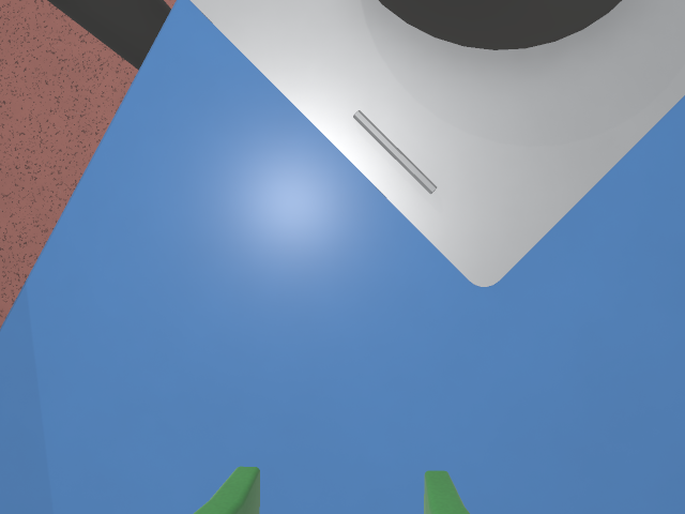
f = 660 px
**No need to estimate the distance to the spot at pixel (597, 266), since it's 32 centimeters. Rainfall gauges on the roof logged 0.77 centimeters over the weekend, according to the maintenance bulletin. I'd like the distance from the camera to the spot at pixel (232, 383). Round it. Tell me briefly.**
33 centimeters.

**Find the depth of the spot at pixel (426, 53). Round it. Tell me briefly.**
32 centimeters from the camera.

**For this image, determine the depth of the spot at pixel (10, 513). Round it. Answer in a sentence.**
It's 34 centimeters away.

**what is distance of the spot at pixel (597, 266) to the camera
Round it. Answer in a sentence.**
It's 32 centimeters.

